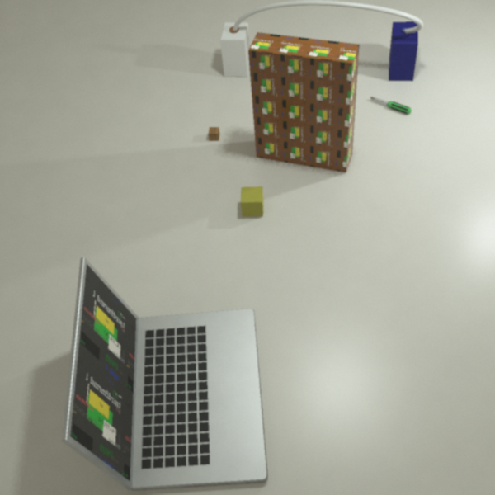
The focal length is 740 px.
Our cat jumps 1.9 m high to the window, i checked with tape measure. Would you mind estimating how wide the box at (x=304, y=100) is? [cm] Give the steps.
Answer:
Distance ≈ 146.8 cm
Edge pixels: (252, 99), (355, 105)
Apparent size = sqrt((355 - 252)^2 + (105 - 99)^2) = 103 px
Physical size = distance * apparent size / focal length = 146.8 * 103 / 740 = 20.4 cm
